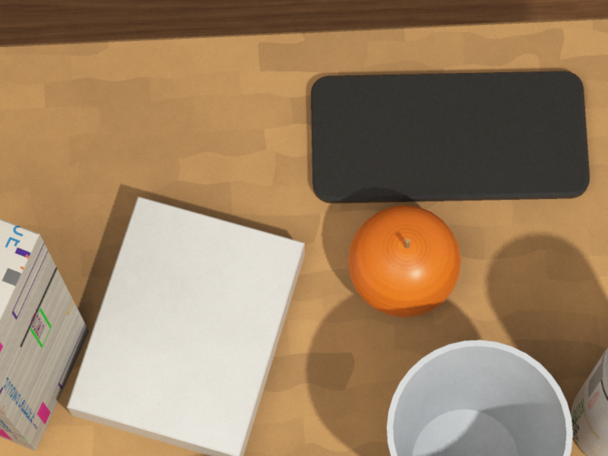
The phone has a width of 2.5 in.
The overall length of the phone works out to 5.1 in.
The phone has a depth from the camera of 33.6 in.
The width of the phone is 2.5 in.
